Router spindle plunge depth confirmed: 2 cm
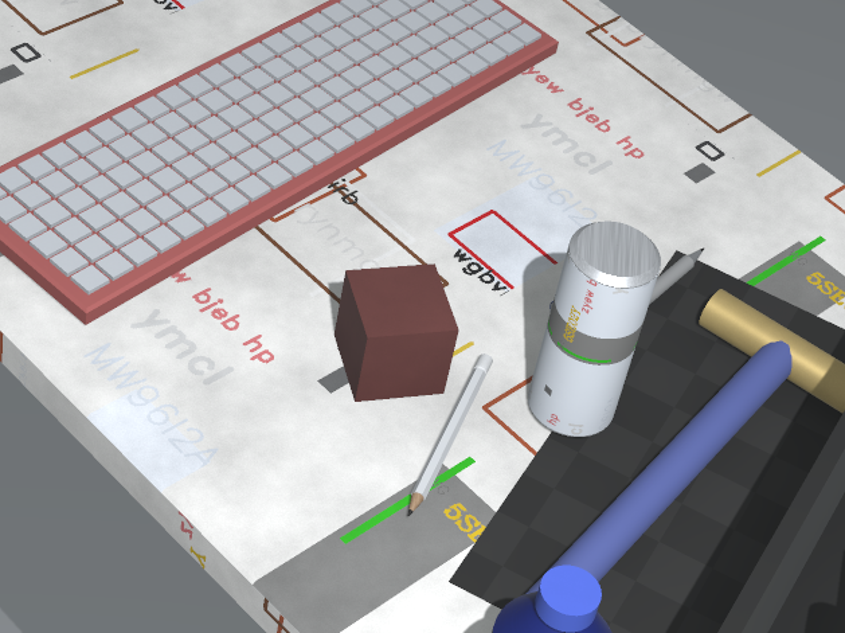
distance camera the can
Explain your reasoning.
Actual size ≈ 5.1 cm
Edge pixels: (549, 315), (635, 342)
Apparent size = √((635 − 549)² + (342 − 315)²) = 90 px
Focal length ≈ 2200 px
Depth = focal length × actual size ÷ apparent size = 2200 × 5.1 ÷ 90 = 124.7 cm
